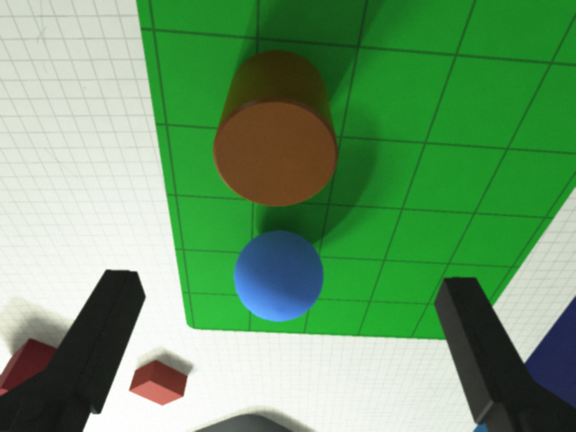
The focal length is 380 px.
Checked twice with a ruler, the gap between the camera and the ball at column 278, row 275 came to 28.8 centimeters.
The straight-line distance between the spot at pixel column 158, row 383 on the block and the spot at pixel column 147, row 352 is 4.1 centimeters.
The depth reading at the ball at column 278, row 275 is 28.8 centimeters.
